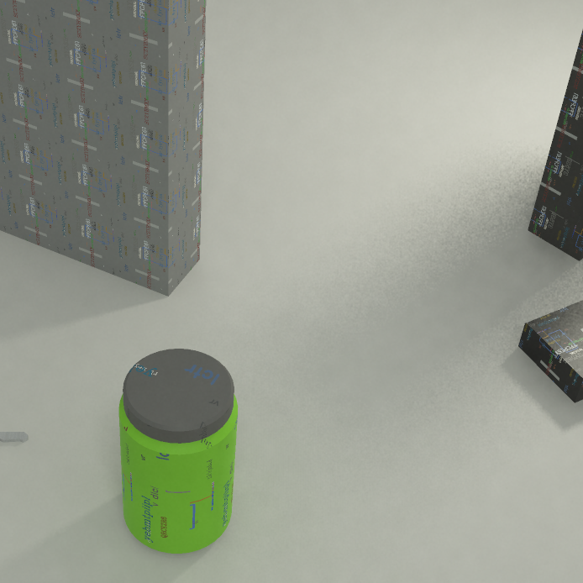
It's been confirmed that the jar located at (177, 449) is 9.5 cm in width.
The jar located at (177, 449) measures 9.5 cm across.
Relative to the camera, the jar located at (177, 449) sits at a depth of 92.2 cm.
